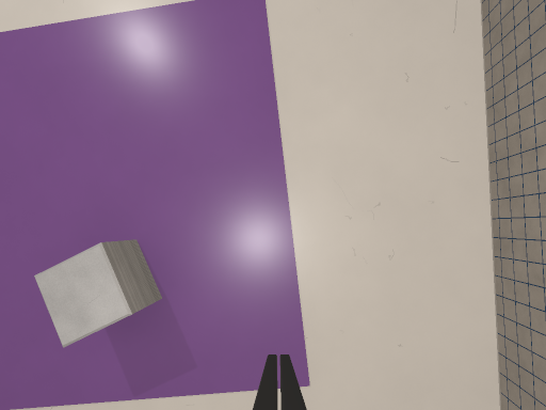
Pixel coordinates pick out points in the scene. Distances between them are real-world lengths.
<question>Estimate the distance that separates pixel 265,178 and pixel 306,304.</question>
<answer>10cm</answer>
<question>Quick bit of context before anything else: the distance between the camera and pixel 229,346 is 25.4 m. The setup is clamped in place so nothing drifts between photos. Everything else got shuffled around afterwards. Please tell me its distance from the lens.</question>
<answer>About 25.4cm, going by the photo. Is 25.4 m a typo?</answer>
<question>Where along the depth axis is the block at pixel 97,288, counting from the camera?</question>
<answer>21.4cm</answer>
